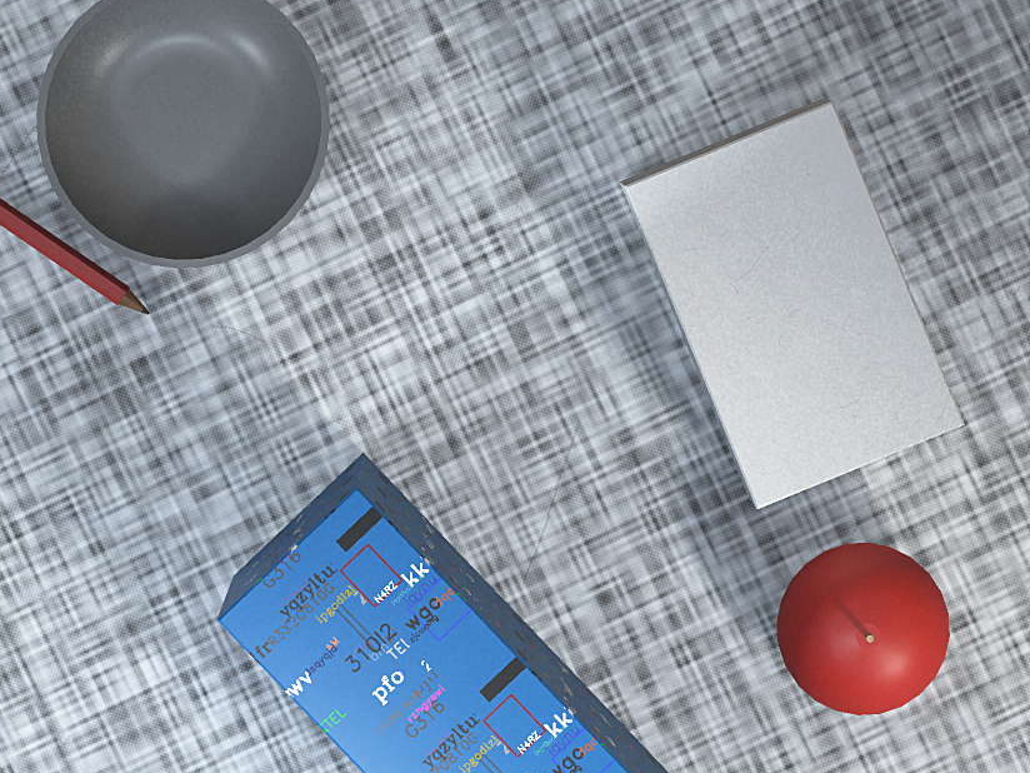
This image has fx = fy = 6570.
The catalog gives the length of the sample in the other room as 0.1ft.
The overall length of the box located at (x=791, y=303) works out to 0.4ft.
